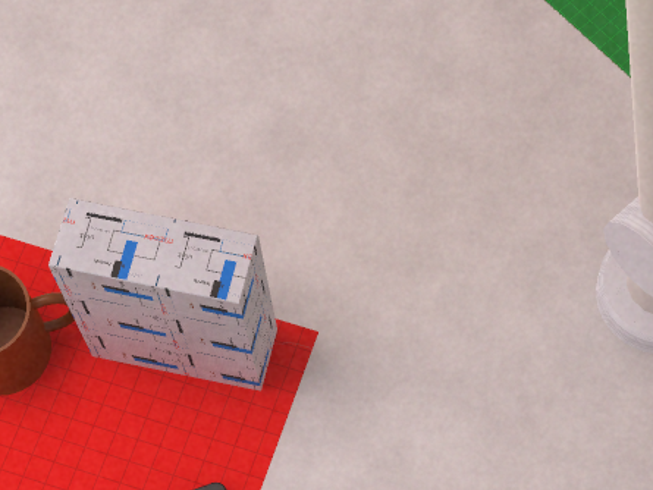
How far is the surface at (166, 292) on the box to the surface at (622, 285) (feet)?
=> Approximately 1.4 feet.
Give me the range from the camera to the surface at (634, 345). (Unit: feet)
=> The camera is 5.2 feet from the surface at (634, 345).
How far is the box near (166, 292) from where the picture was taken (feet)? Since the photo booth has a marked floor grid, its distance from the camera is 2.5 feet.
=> Depth: 2.5 feet.
